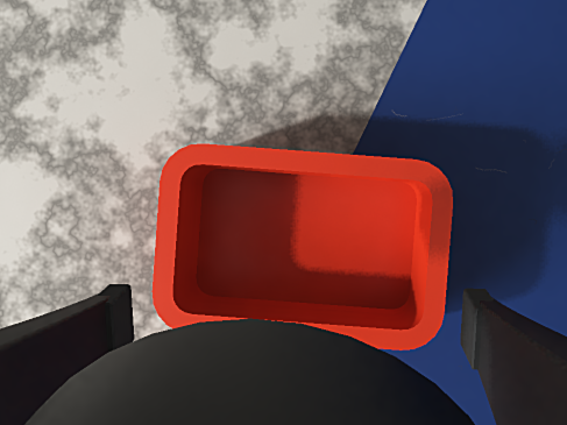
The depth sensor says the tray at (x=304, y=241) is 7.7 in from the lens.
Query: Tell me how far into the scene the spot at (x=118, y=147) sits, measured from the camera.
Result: about 8 in
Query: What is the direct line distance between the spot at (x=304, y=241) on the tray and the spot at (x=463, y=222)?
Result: about 2.1 in
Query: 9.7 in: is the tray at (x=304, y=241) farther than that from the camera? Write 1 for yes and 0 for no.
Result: 0
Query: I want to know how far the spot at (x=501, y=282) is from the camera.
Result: about 7.6 in
